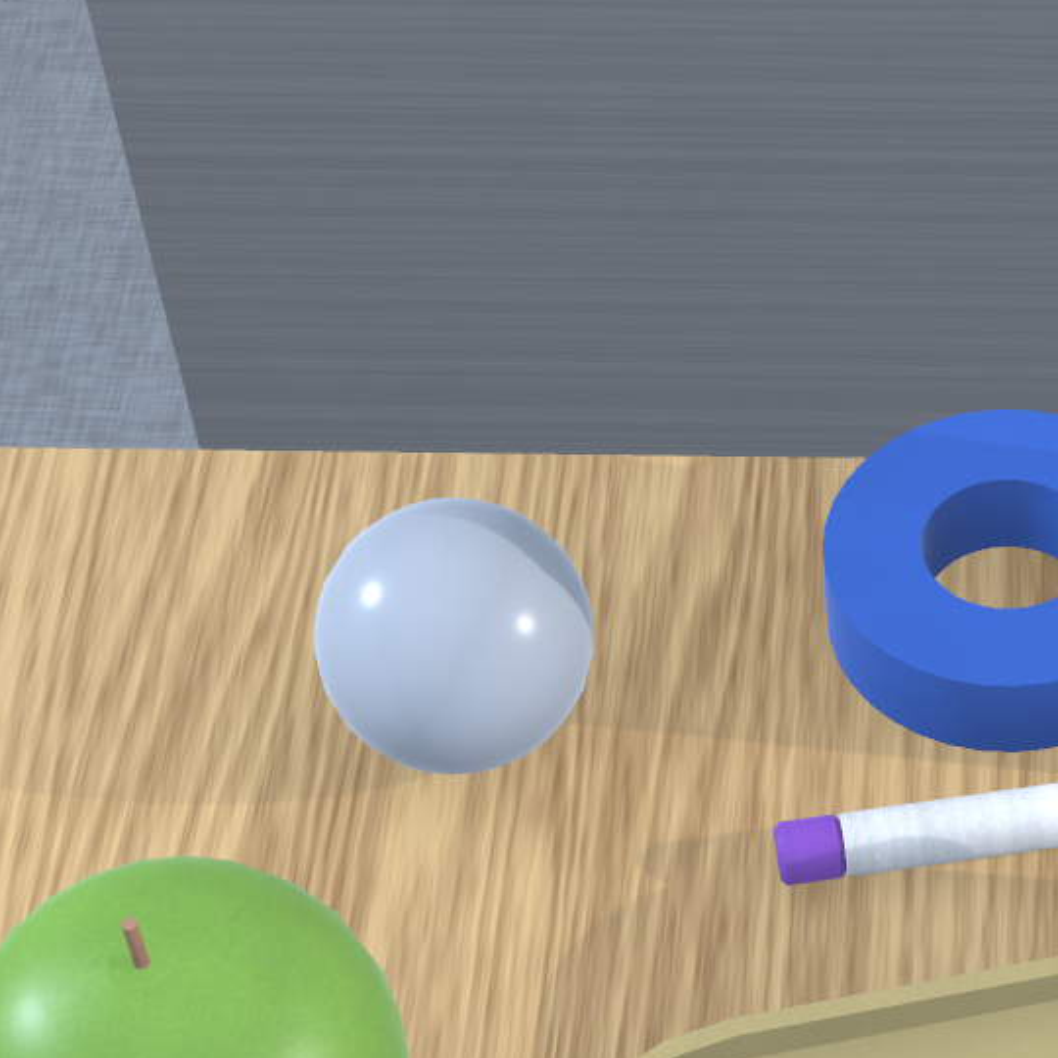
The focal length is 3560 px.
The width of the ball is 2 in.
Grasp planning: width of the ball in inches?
2 in.
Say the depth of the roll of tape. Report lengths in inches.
Roughly 27 in.
